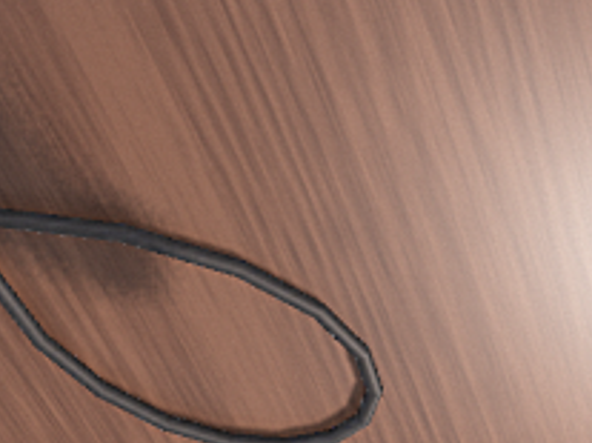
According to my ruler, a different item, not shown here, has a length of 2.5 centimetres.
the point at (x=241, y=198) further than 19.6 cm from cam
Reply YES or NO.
NO
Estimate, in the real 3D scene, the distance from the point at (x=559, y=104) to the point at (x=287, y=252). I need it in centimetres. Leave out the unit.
5
